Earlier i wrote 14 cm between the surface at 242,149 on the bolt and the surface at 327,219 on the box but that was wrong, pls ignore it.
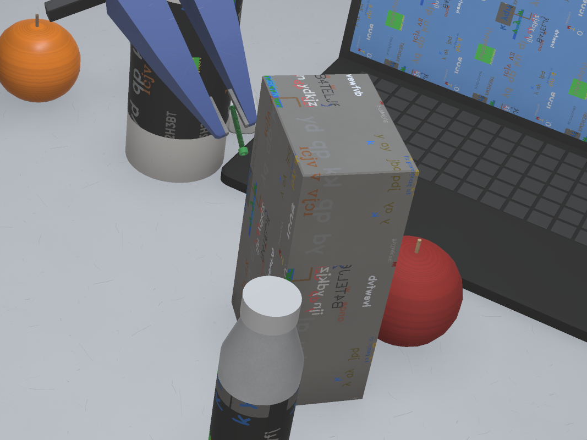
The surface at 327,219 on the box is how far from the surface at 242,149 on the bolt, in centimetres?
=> approx. 6.8 cm
